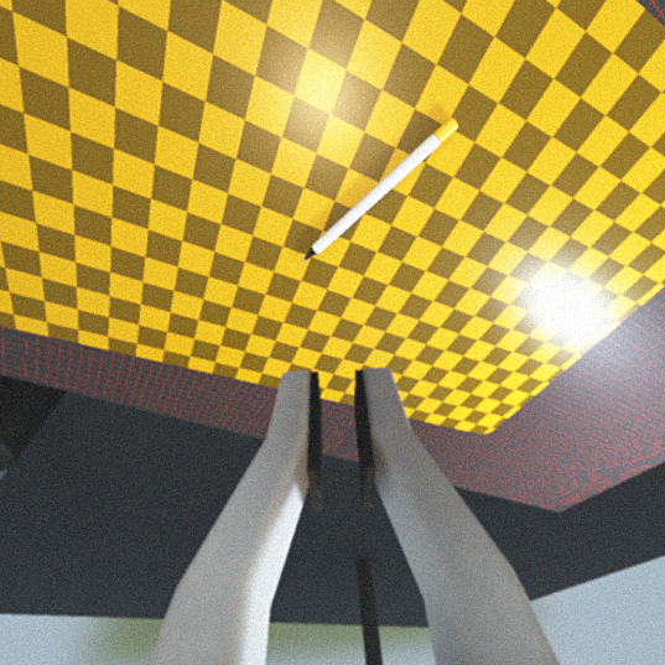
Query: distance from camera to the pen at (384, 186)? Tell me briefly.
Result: Looks like 8.7 inches.
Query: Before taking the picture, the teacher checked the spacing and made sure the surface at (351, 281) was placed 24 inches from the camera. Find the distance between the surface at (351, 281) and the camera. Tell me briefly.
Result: According to the information above, 24 inches.
